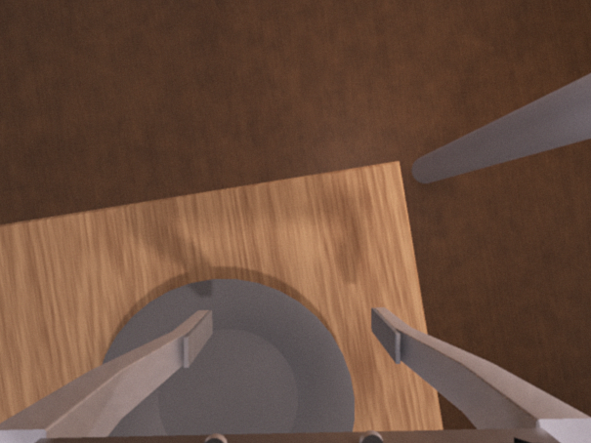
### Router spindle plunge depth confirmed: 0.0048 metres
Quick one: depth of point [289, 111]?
0.882 metres.

